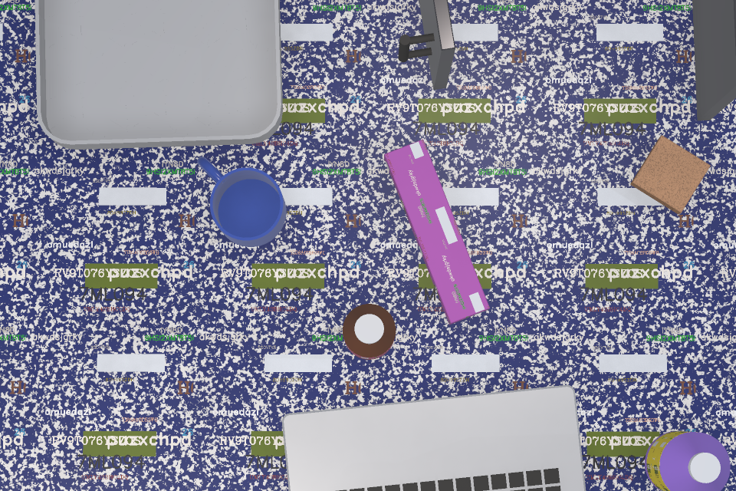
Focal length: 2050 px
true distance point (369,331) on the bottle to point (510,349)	0.21 m
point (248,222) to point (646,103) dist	0.45 m
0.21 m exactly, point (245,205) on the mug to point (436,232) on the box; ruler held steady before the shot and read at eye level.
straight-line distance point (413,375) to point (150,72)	0.43 m
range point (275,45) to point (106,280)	0.31 m
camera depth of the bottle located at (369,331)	2.06 m
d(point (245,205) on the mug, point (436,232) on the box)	0.21 m
